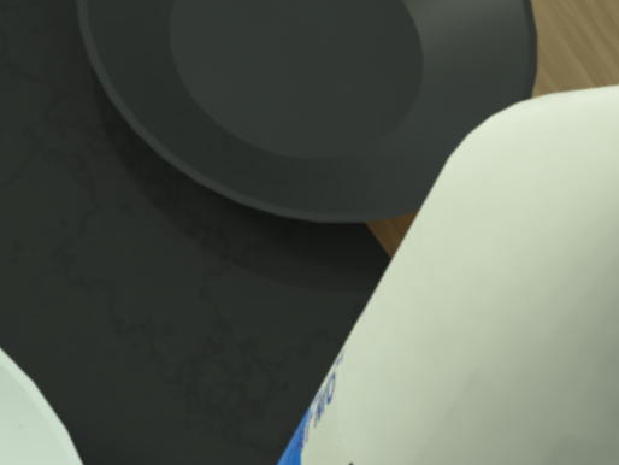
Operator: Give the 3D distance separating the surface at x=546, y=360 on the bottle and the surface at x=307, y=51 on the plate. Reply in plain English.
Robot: That's roughly 329 millimeters.
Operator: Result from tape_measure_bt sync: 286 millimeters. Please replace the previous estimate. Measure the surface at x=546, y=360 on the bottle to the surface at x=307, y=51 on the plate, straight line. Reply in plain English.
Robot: I get 286 millimeters.
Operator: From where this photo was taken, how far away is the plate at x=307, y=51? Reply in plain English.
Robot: It's 789 millimeters away.
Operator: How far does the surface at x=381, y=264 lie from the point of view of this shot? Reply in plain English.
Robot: 766 millimeters.
